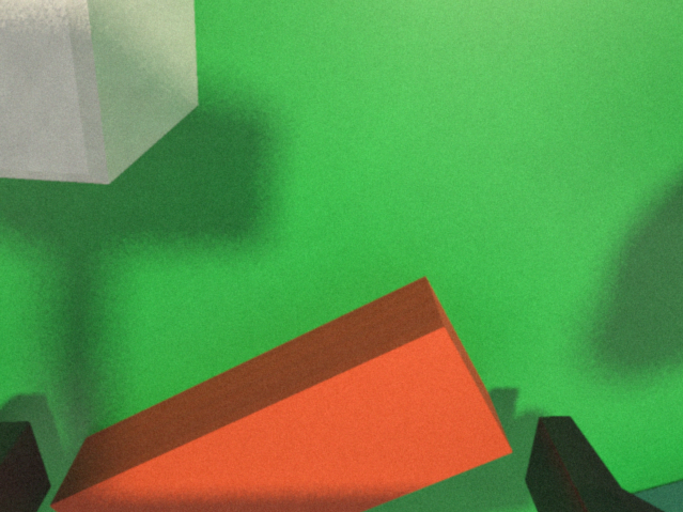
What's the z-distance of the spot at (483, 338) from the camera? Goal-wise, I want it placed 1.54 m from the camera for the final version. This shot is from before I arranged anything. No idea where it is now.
0.127 m
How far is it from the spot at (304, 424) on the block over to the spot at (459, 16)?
0.084 m
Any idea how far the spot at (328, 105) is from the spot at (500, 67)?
0.033 m
